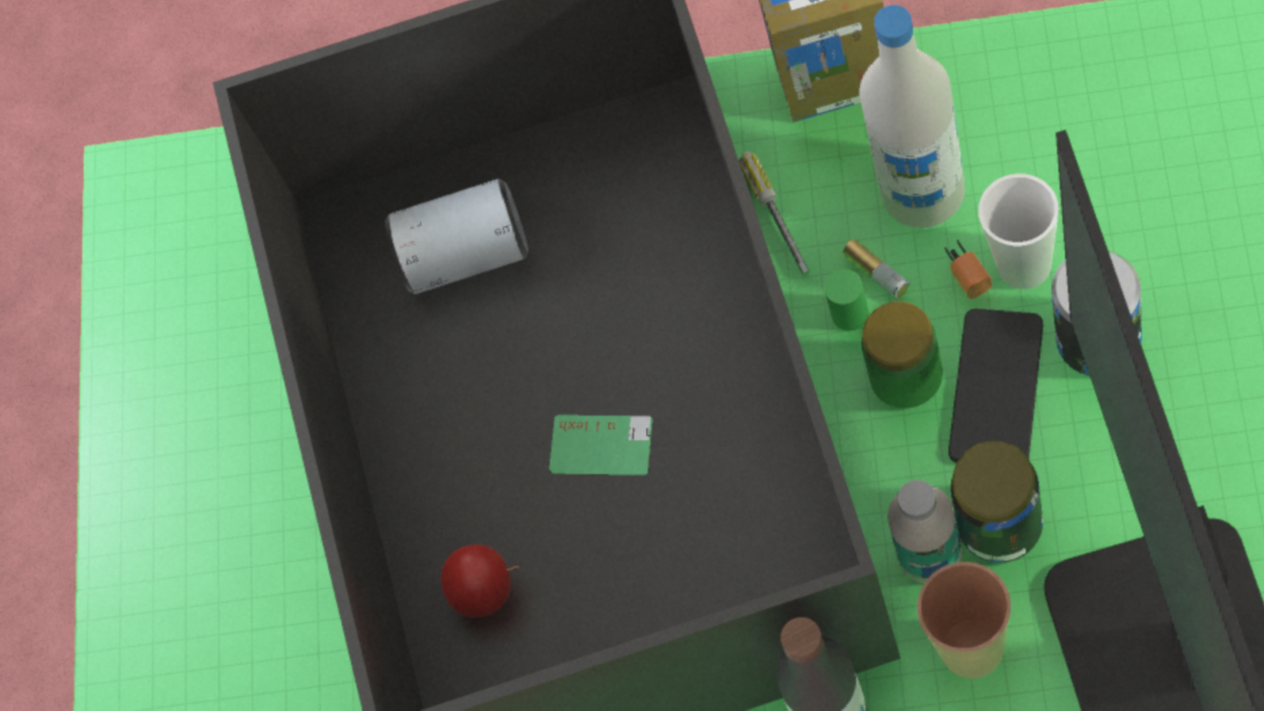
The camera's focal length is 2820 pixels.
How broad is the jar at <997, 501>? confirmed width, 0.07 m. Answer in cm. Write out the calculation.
Physical span = 7.0 cm (from the question)
No estimate is needed, so the answer is 7.0 cm.
